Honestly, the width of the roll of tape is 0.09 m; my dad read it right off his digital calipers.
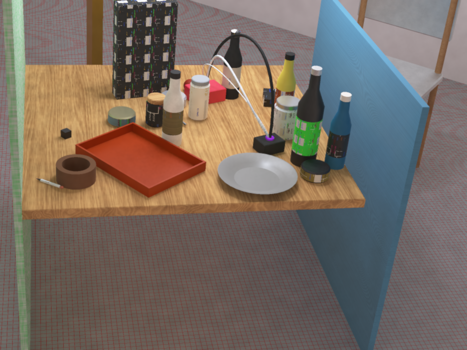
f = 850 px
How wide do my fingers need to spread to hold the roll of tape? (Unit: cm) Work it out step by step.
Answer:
Real size ≈ 9.0 cm (your figure)
So the width is 9.0 cm.
